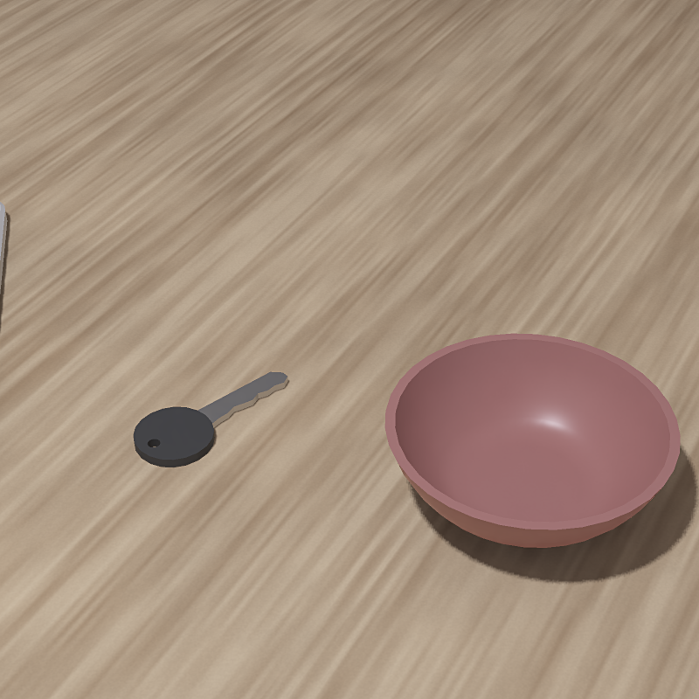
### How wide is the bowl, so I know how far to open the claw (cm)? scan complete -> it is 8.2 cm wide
8.2

